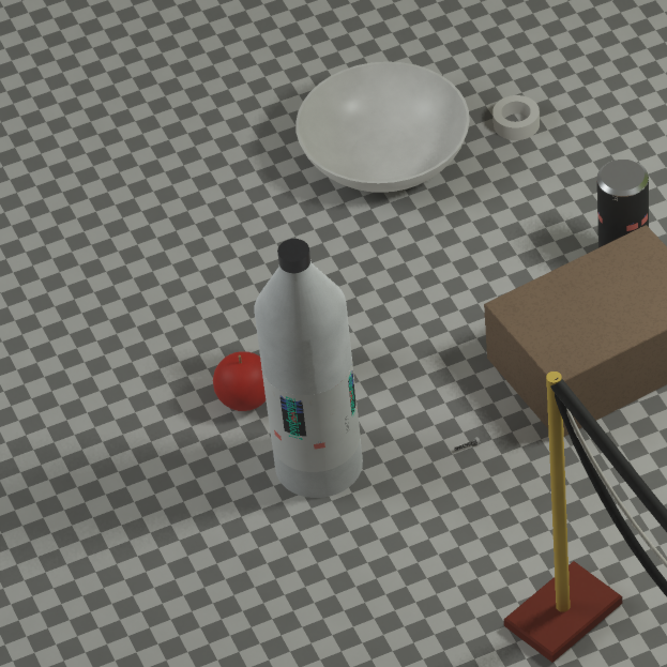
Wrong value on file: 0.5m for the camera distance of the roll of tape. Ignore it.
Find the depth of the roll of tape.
Approximately 3.8m.
